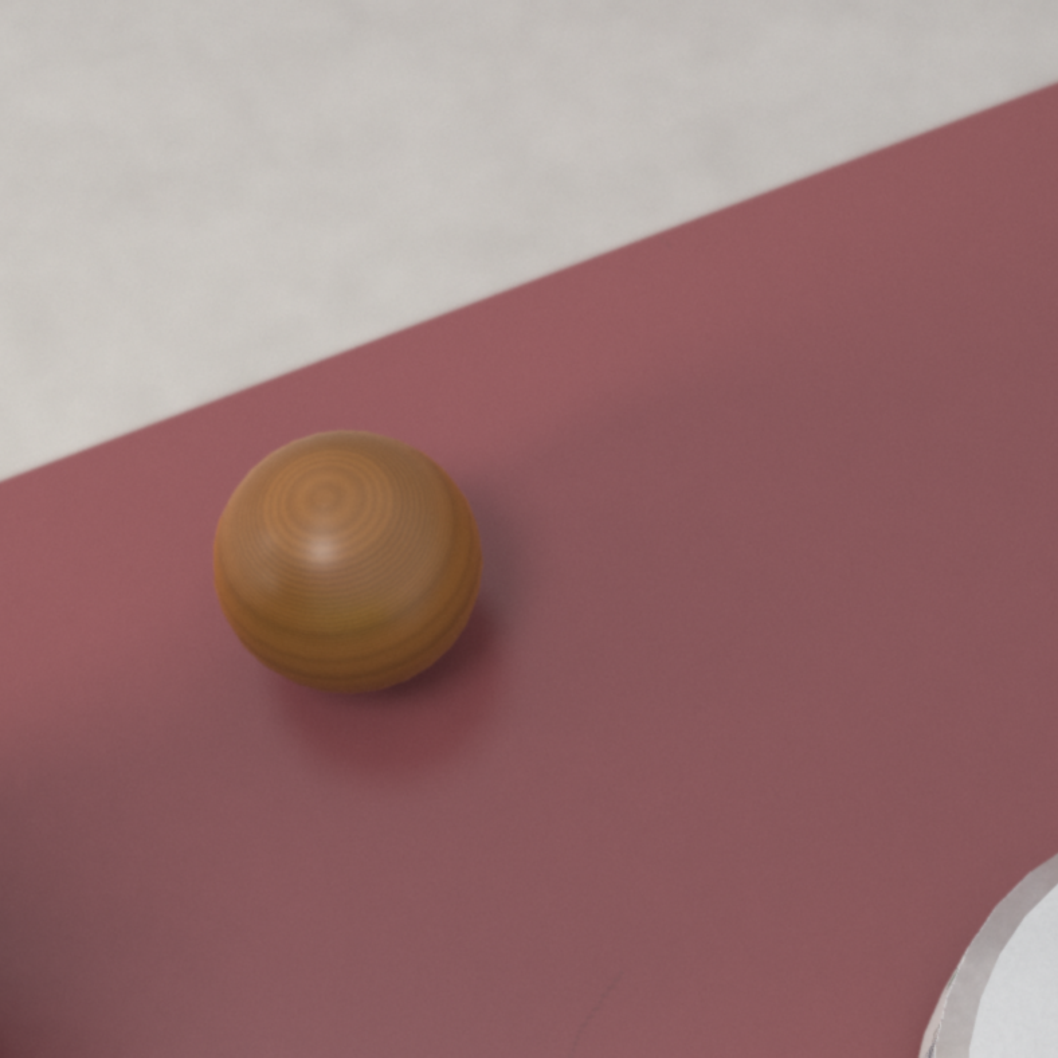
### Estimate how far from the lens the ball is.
Roughly 25 centimetres.

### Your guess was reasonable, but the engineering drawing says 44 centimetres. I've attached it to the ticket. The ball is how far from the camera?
The depth is 44 centimetres.

